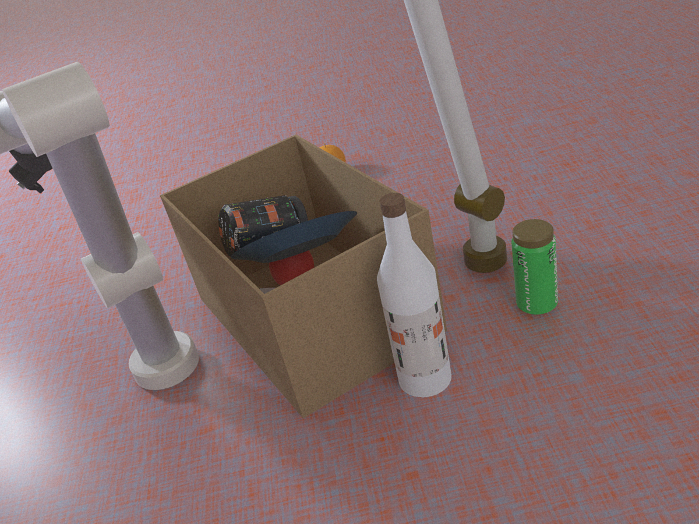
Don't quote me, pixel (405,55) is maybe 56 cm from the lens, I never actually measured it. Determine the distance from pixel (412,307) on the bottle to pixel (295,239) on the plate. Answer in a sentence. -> A straight line from pixel (412,307) on the bottle to pixel (295,239) on the plate would be 22.2 cm long.
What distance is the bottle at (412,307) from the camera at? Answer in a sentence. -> Seen from the camera, the bottle at (412,307) lies at a depth of 91.7 cm.
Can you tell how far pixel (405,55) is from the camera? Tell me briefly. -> Measured from the camera, pixel (405,55) is 210.6 cm away.
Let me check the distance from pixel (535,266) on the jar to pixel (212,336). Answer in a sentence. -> Taking depth into account, pixel (535,266) on the jar and pixel (212,336) are 53.6 cm apart.
